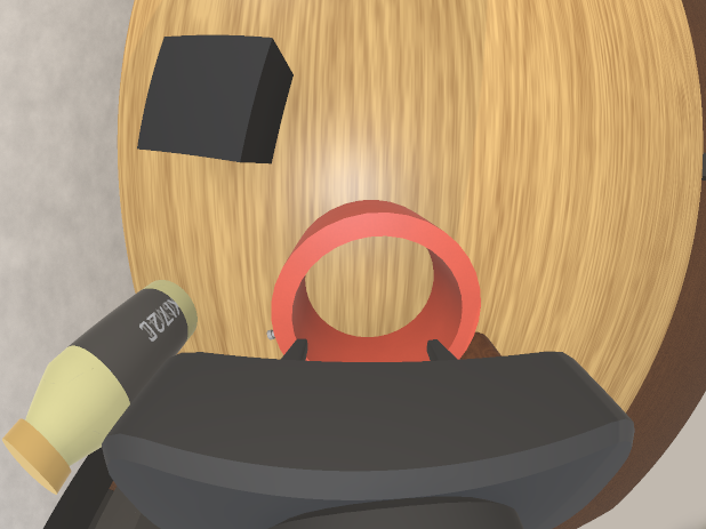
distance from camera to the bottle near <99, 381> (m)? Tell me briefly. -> 0.085 meters or so.
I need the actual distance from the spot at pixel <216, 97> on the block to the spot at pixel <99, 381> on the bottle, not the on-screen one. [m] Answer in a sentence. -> I get 0.124 meters.
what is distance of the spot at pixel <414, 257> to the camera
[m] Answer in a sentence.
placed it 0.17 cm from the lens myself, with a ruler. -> About 0.169 meters, going by the photo. Is 0.17 cm a typo?
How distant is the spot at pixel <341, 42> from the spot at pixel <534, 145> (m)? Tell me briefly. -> About 0.127 meters apart.
